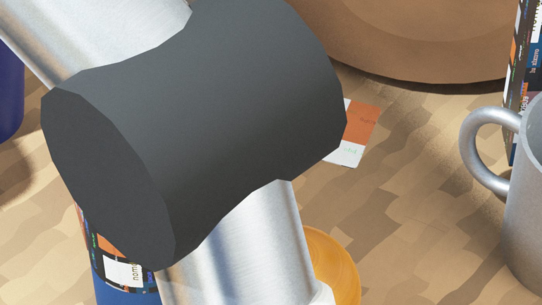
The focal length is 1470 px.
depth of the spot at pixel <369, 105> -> 924 millimetres
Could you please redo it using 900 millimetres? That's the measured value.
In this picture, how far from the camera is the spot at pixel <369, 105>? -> 900 millimetres
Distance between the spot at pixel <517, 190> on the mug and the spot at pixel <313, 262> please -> 121 millimetres
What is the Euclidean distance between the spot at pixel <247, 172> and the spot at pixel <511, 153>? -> 406 millimetres
